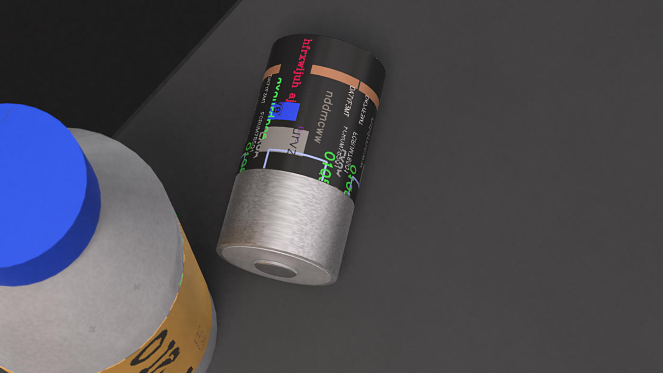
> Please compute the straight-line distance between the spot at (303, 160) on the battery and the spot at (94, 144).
Just about 7.9 centimeters.
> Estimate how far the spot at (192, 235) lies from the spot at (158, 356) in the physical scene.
That's roughly 7.3 centimeters.
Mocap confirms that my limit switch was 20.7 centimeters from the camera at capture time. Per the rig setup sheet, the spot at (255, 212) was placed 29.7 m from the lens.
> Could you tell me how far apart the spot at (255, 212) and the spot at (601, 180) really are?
About 10.3 centimeters apart.
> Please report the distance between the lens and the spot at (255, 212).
That 29.7 m doesn't fit this picture. I'd estimate 29.7 centimeters.
